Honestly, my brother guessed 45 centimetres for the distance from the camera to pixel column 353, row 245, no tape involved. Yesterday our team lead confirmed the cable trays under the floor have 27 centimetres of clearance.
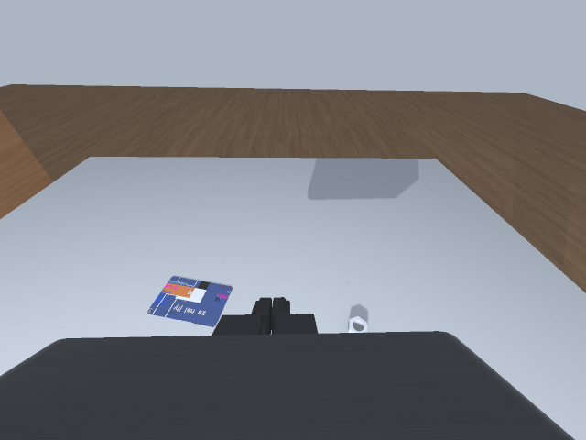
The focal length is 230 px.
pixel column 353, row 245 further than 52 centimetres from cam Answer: No
